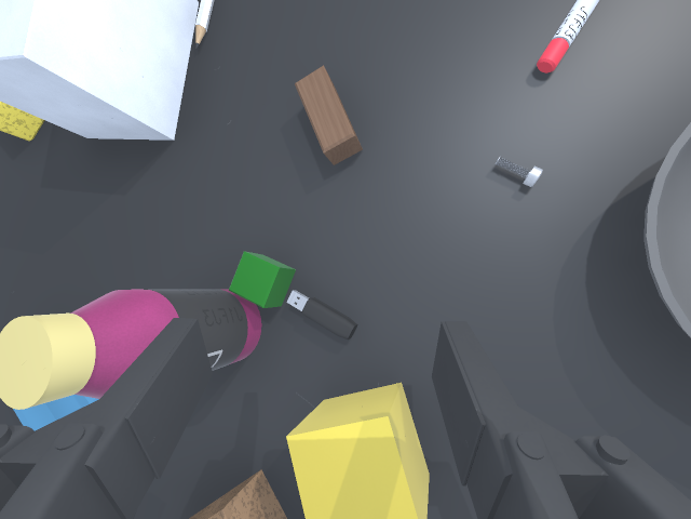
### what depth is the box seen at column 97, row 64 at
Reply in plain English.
It's 17.8 cm away.

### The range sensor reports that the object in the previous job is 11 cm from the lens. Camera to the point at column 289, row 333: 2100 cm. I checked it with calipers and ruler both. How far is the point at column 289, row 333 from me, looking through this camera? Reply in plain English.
About 19.3 cm, going by the photo. Is 2100 cm a typo?

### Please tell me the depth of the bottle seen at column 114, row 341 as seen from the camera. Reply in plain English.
Estimated at 11.7 cm.

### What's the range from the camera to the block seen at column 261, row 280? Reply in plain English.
That's 17.6 cm.

